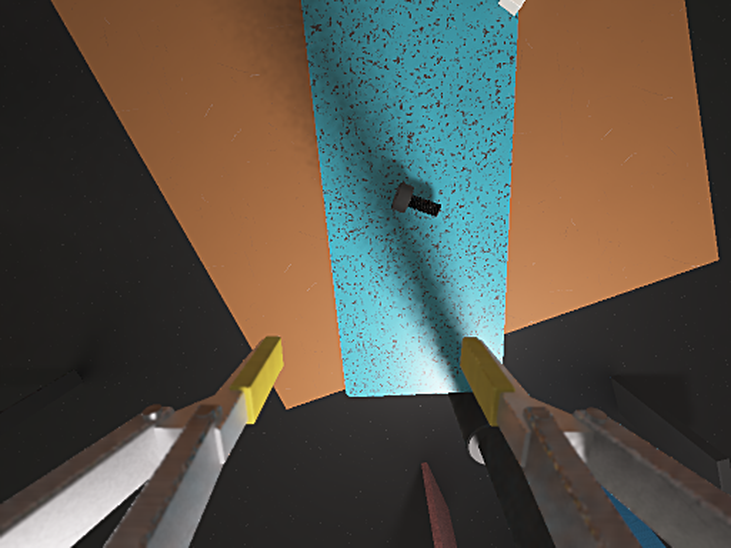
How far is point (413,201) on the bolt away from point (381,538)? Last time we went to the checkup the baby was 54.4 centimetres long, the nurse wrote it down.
Approx. 234.9 centimetres.
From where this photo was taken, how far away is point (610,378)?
Approx. 155.1 centimetres.
